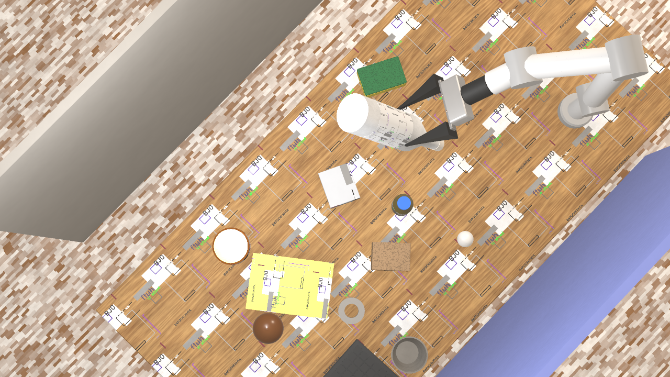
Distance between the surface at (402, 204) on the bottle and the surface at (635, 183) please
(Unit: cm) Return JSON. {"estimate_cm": 86}
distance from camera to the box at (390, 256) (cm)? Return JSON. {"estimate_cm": 227}
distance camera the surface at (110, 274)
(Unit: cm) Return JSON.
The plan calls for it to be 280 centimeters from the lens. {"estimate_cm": 301}
